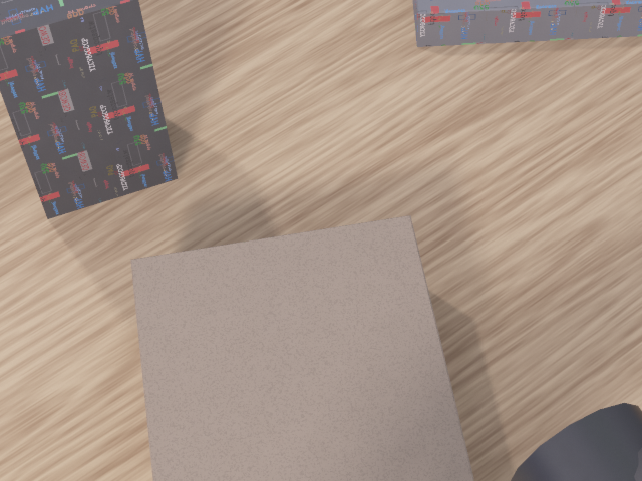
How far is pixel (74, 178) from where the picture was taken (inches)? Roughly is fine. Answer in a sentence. The camera is separated from pixel (74, 178) by 33in.
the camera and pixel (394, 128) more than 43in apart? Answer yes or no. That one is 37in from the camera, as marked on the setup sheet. No.
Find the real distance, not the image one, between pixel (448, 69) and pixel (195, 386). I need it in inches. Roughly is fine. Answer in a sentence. The segment joining pixel (448, 69) and pixel (195, 386) has a length of 13in.
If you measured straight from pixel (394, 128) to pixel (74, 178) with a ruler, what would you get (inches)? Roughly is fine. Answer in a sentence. The 3D distance between pixel (394, 128) and pixel (74, 178) comes to 9in.
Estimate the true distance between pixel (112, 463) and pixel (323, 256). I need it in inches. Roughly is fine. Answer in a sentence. Measured point to point, pixel (112, 463) and pixel (323, 256) are 7in apart.
